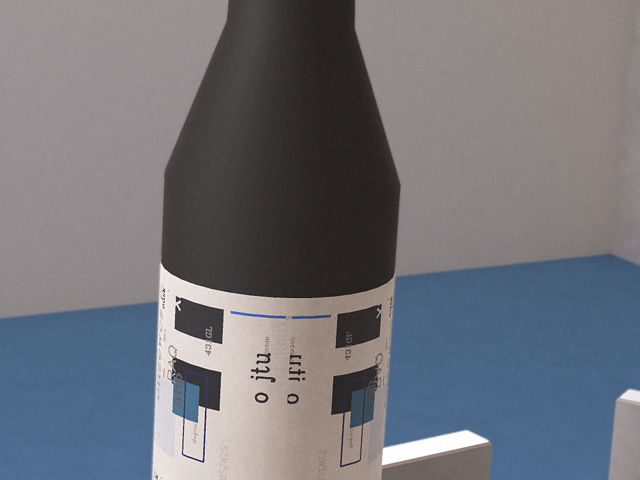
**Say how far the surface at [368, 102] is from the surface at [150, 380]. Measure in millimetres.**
About 3455 millimetres

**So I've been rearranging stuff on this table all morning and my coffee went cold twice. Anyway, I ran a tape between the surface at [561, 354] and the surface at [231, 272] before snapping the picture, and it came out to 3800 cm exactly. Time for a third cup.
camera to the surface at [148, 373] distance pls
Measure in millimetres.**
About 3984 millimetres

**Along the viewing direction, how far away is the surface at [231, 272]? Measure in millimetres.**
About 514 millimetres

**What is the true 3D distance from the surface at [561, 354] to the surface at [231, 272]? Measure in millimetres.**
I think there's been a mix-up: it looks like 3770 millimetres, not 3800 cm.

